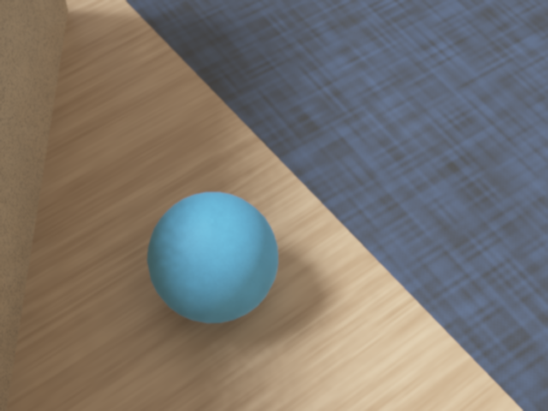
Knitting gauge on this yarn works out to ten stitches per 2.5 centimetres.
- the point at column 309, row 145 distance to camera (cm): 47.9
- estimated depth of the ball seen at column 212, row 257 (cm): 37.7
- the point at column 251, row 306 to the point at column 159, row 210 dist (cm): 8.5
